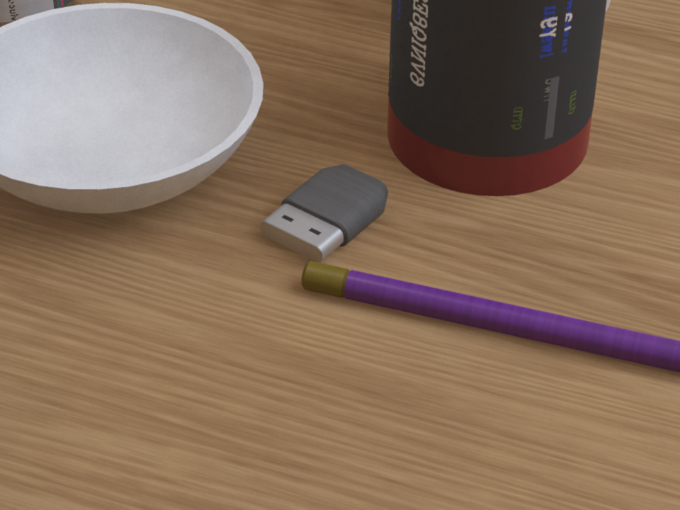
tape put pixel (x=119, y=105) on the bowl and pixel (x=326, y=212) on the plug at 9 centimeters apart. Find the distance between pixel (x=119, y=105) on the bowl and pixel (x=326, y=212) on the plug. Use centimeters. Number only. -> 9
